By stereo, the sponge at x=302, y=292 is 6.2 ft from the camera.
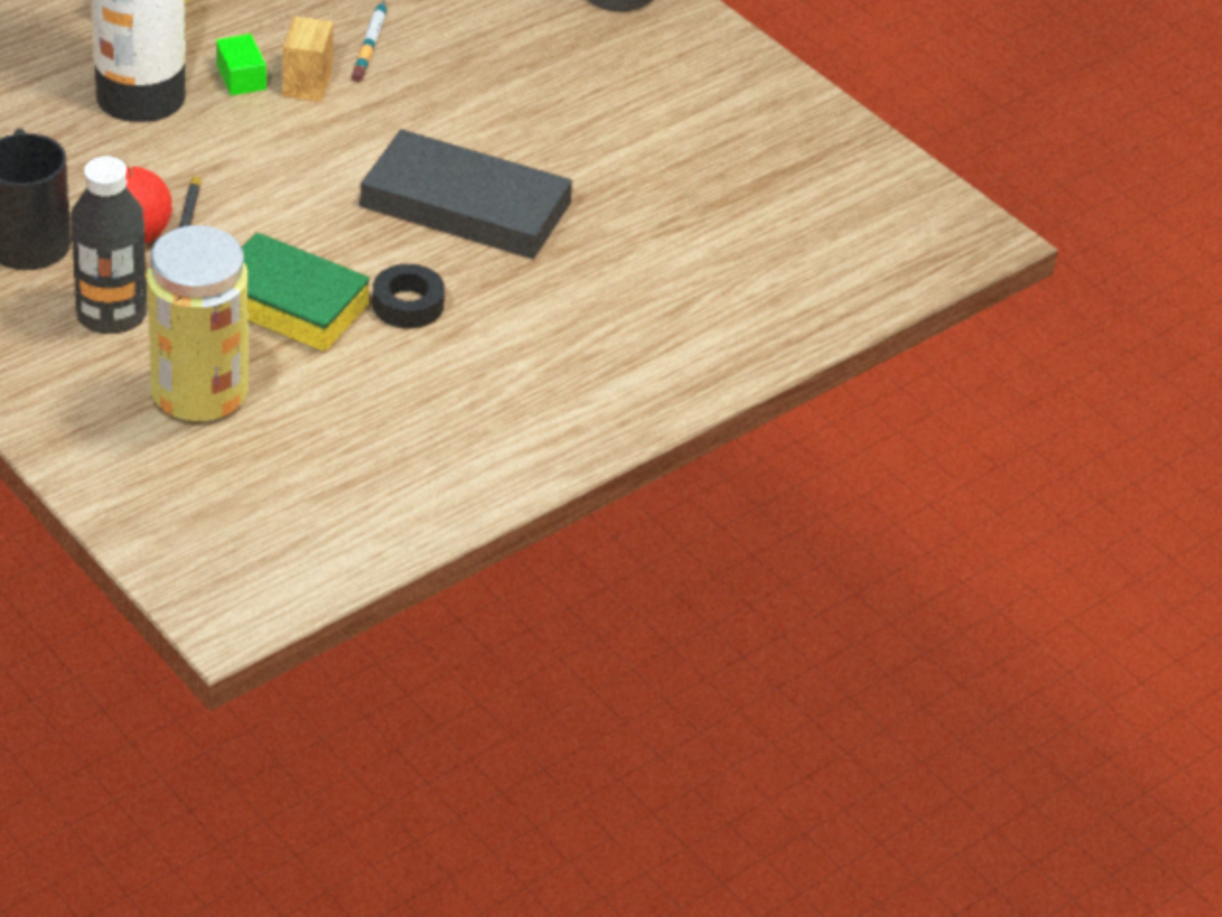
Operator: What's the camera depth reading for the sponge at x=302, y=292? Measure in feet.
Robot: 6.2 ft
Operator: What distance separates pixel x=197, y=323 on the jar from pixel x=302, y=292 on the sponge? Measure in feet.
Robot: 0.4 ft
